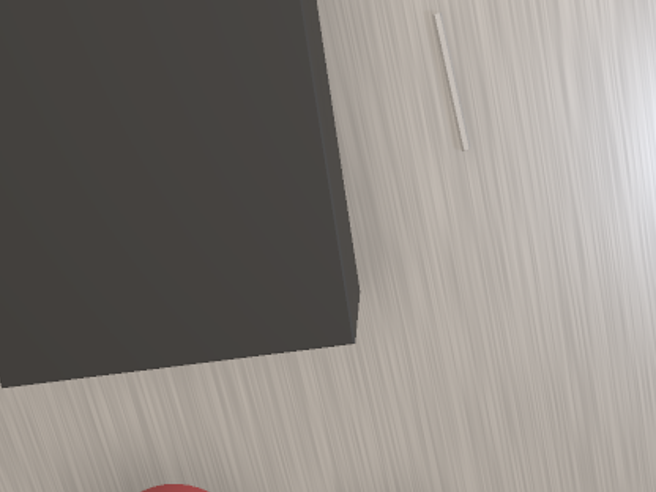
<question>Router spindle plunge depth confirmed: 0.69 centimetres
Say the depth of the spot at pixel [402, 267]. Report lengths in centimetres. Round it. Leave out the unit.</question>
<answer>35</answer>
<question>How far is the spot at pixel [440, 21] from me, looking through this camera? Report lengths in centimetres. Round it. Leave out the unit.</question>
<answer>32</answer>
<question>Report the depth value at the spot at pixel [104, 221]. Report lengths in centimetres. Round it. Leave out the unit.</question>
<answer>29</answer>
